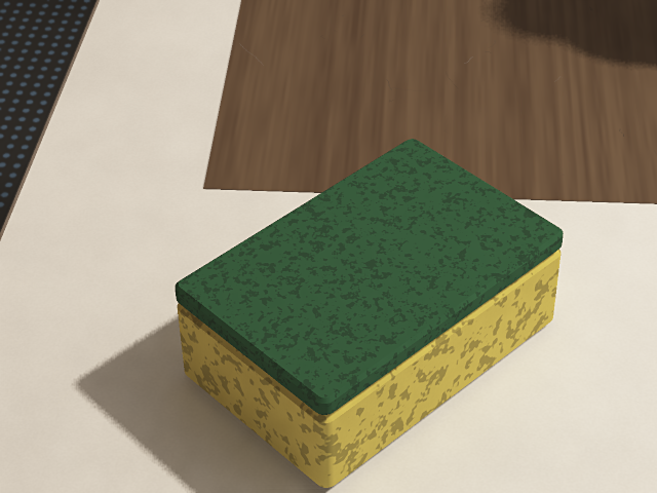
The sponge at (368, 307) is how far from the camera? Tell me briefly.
38 centimetres from the camera.
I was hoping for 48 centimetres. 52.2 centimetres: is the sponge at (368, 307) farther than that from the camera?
no
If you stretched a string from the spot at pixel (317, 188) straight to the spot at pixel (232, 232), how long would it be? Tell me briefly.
Roughly 3.2 centimetres.
